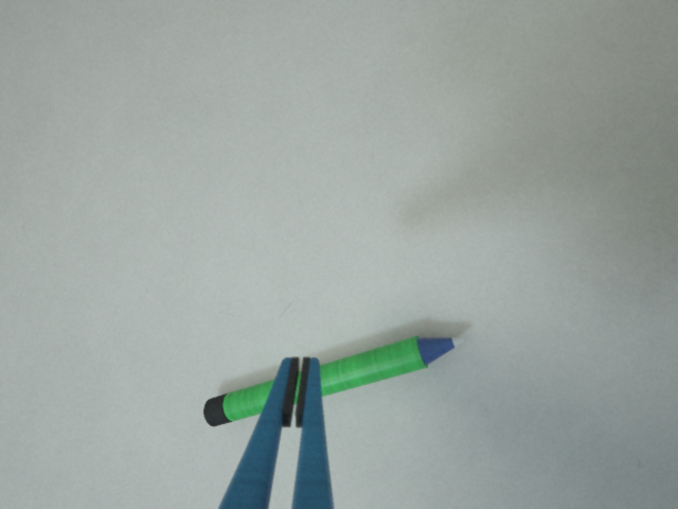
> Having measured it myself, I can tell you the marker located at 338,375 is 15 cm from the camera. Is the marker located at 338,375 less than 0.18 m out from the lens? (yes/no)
Yes.
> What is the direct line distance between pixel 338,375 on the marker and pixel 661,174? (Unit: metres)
~0.125 m.
